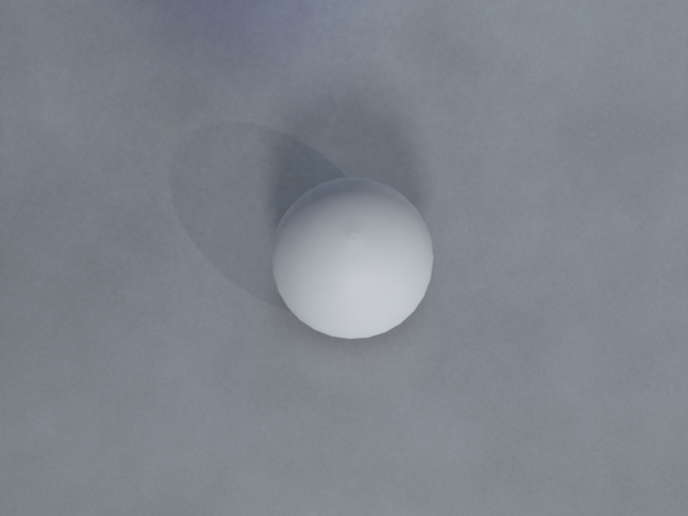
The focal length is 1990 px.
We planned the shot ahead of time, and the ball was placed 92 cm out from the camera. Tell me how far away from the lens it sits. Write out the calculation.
Distance ≈ 92.0 cm (as stated)
So the depth is 92.0 cm.
